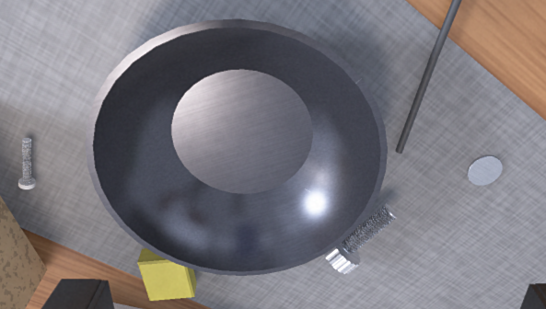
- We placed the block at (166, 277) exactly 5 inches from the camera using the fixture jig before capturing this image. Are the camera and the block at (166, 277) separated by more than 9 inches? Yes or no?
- No.
